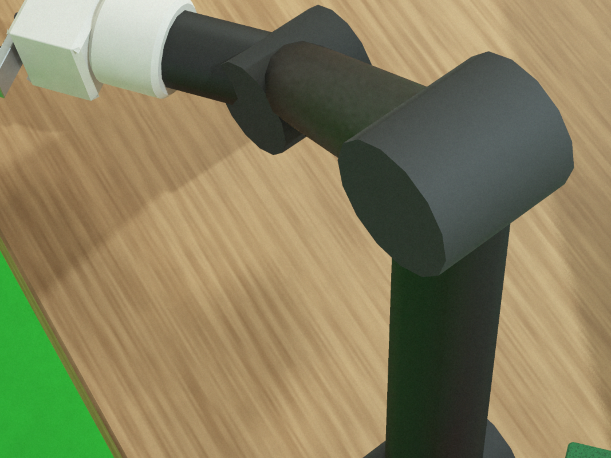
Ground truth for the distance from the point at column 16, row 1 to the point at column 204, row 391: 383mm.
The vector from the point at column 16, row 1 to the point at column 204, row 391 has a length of 383mm.
